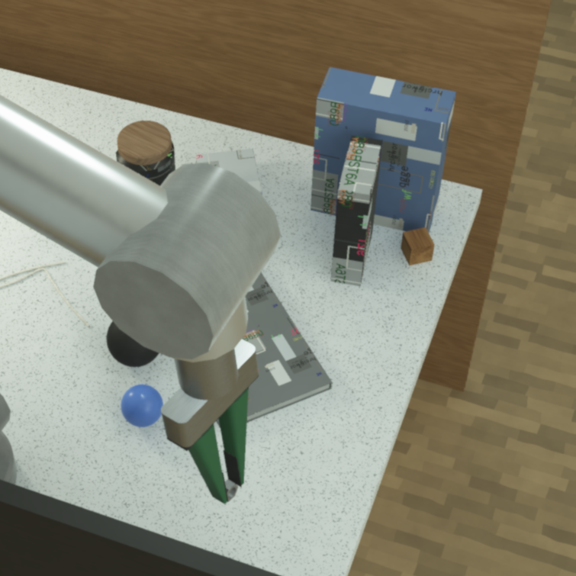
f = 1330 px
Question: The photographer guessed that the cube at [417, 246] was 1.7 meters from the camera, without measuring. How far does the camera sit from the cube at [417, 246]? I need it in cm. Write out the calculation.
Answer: True size ≈ 4.1 cm
Endpoints: (401, 250), (434, 242)
Size in the image = √((434 - 401)² + (250 - 242)²) = 34 px
Depth = focal length × true size / size in the image = 1330 × 4.1 / 34 = 160.4 cm
